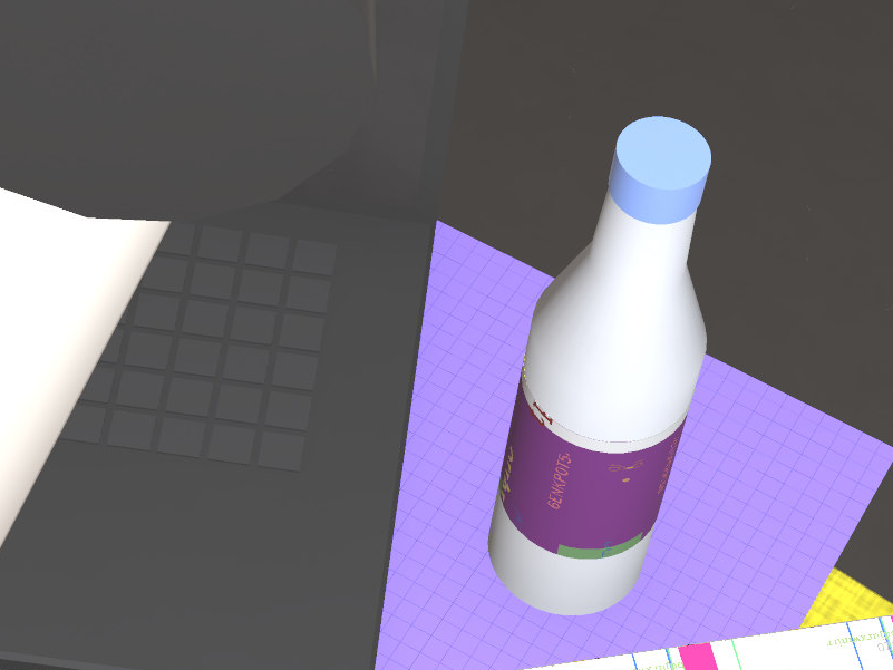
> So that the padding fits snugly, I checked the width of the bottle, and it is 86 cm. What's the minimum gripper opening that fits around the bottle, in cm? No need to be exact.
About 6 cm, going by the photo. Is 86 cm a typo?
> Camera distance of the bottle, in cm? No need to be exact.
88 cm.
